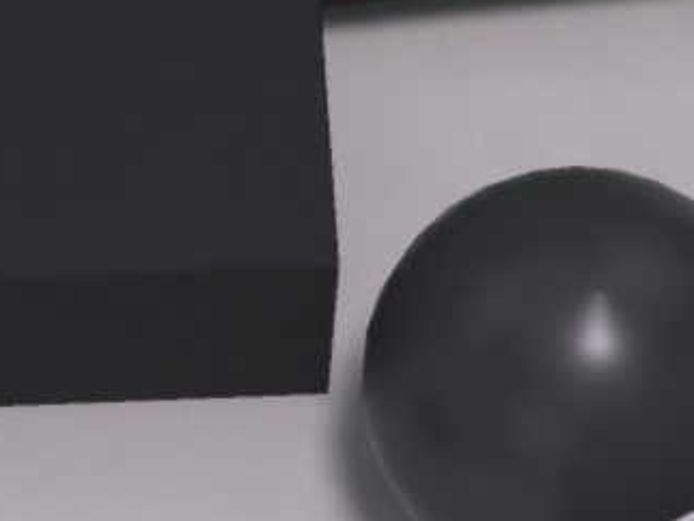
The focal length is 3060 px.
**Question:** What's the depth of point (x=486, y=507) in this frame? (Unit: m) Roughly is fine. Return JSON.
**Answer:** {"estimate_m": 0.29}

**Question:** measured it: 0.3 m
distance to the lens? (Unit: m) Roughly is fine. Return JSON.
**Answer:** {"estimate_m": 0.3}

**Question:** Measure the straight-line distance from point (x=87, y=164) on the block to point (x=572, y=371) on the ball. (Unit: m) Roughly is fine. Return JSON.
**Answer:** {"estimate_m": 0.06}

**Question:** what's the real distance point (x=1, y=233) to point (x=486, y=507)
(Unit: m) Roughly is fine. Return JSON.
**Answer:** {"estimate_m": 0.06}

